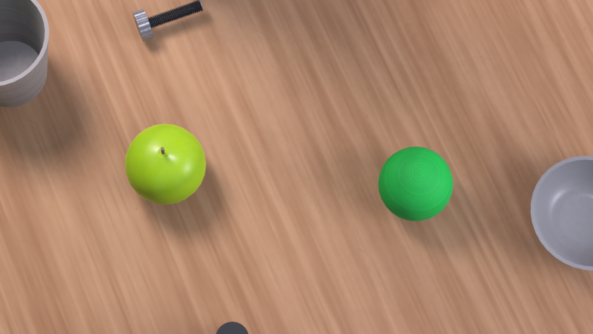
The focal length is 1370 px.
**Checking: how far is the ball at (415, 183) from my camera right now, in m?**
about 0.99 m

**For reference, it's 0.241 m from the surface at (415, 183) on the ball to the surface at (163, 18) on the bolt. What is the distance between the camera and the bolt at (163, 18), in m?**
about 1.064 m

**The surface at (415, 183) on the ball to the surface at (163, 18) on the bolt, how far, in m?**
0.241 m

